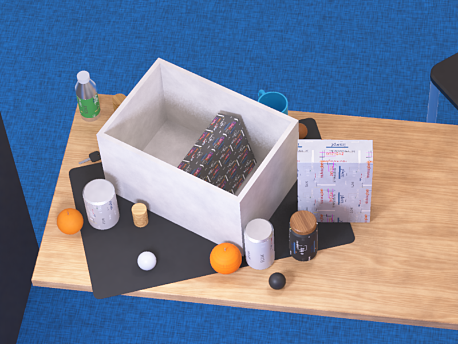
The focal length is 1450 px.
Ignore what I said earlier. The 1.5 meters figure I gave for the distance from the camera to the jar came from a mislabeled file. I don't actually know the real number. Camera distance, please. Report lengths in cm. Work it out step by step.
True size: about 6.3 cm
Endpoints: (289, 235), (317, 235)
Apparent size = 317 - 289 = 28 px
Distance from the camera = focal length * true size / apparent size = 1450 * 6.3 / 28 = 326.2 cm
